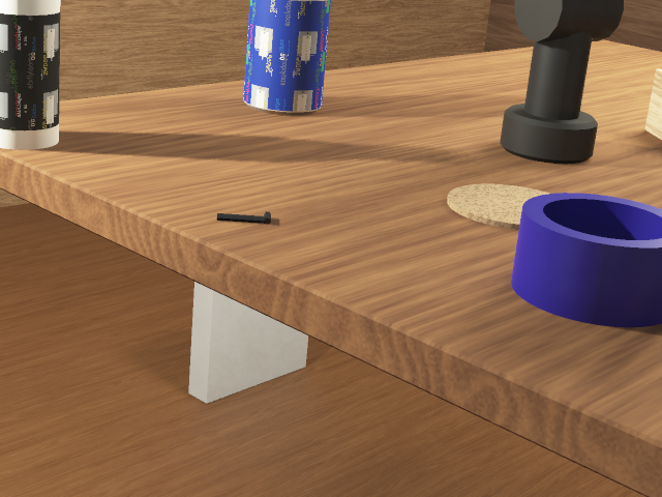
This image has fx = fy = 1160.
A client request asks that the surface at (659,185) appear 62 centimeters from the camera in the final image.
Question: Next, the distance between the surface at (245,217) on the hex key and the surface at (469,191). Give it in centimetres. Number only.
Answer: 19

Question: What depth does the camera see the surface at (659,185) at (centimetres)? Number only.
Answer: 95

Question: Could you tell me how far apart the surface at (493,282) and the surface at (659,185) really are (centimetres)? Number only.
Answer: 31

